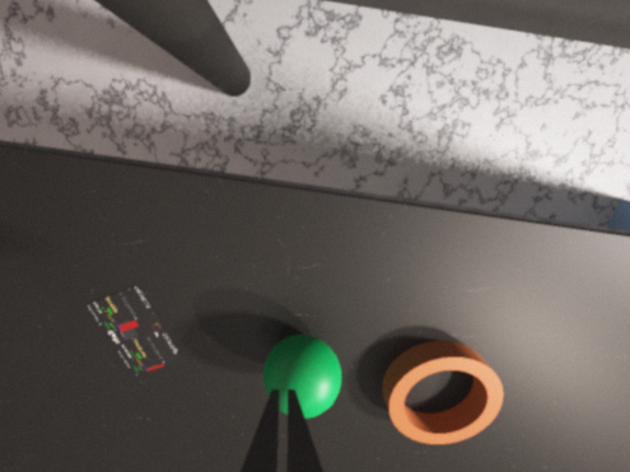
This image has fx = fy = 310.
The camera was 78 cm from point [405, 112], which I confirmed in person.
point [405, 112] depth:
78 cm.
